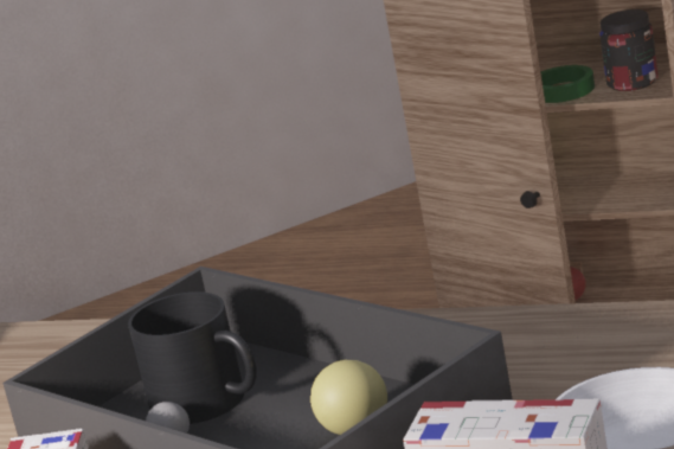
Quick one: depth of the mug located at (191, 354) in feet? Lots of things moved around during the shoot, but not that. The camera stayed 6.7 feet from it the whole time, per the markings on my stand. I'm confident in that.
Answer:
6.7 feet
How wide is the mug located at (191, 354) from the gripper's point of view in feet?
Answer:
0.3 feet
